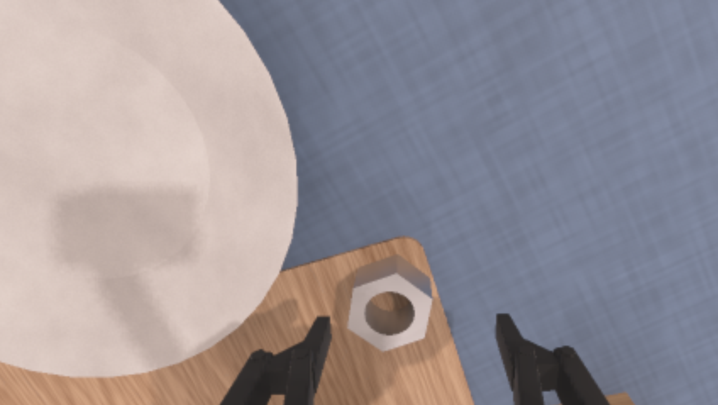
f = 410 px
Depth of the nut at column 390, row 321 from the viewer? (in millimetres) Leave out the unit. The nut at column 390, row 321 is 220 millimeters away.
220

